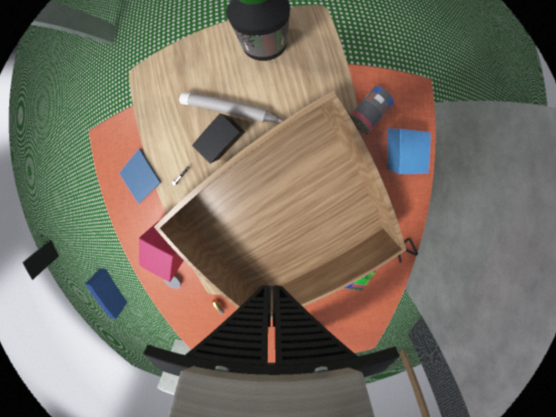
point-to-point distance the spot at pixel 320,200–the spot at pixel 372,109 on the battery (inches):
5.6
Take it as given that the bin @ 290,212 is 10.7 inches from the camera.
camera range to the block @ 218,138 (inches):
7.8
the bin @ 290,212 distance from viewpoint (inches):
10.7
